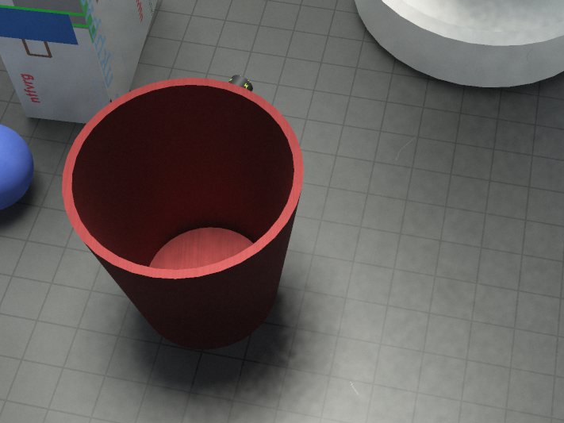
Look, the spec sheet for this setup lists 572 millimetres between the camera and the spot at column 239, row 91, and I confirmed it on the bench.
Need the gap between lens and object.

The camera is 572 millimetres from the spot at column 239, row 91.

